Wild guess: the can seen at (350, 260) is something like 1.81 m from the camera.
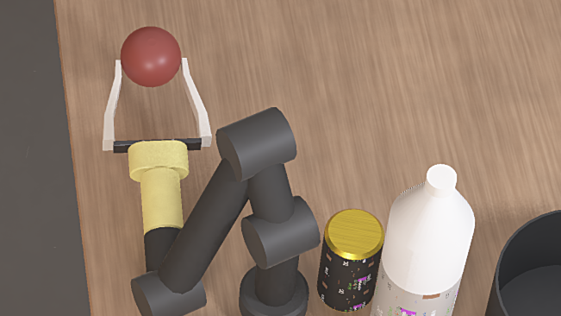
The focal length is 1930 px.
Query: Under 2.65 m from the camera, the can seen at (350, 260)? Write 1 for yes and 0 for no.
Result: 1
